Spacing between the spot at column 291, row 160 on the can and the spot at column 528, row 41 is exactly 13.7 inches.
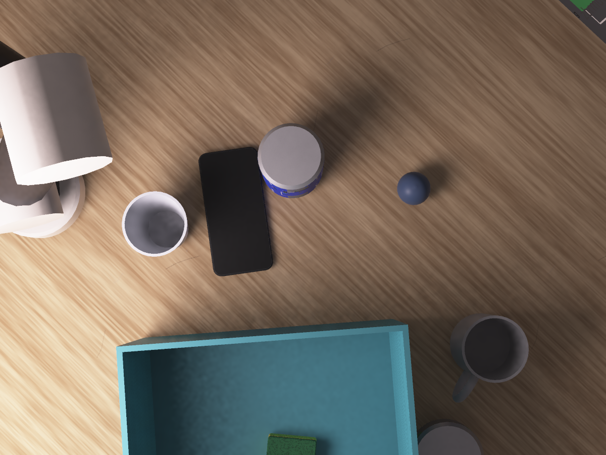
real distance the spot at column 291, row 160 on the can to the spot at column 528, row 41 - 13.7 inches.
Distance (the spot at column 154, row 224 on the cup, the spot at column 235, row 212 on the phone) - 3.9 inches.
